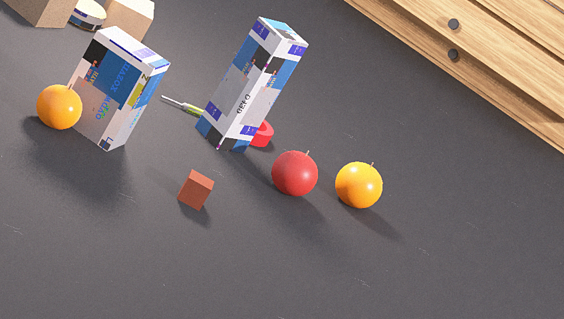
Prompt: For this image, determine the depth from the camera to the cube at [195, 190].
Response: 2.38 m.

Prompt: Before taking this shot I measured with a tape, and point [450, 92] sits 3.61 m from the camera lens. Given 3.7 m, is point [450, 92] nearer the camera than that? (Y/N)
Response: Y.

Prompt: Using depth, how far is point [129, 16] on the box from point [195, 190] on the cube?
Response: 0.57 m.

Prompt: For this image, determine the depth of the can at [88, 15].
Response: 2.64 m.

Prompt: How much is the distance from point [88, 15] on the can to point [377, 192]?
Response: 0.57 m.

